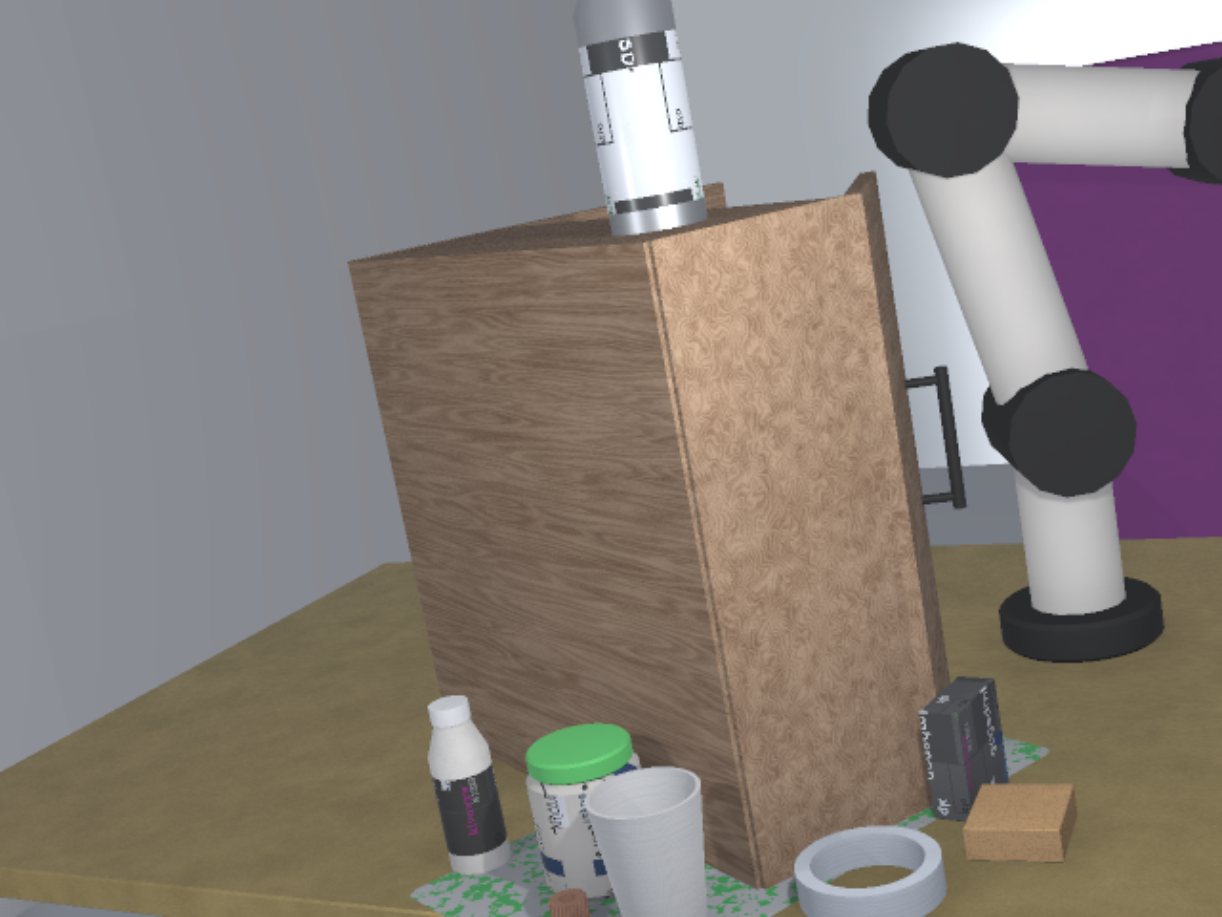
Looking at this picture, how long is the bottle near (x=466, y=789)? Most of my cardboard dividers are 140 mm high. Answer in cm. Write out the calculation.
Depth: about 118.9 cm
Opposite edges: (446, 698), (483, 872)
Size in the image = sqrt((483 - 446)^2 + (872 - 698)^2) = 178 px
Focal length: about 1600 px
Physical size = depth * size in the image / focal length = 118.9 * 178 / 1600 = 13.2 cm
